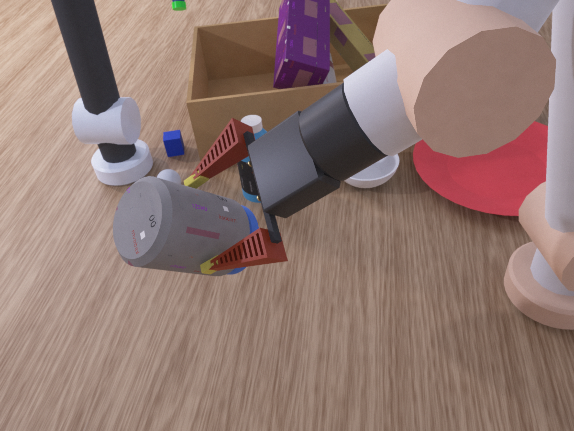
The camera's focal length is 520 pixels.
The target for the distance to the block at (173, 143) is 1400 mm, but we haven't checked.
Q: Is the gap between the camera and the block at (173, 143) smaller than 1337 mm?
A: yes
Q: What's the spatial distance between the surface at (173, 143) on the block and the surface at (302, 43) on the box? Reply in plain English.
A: A straight line from the surface at (173, 143) on the block to the surface at (302, 43) on the box would be 280 mm long.
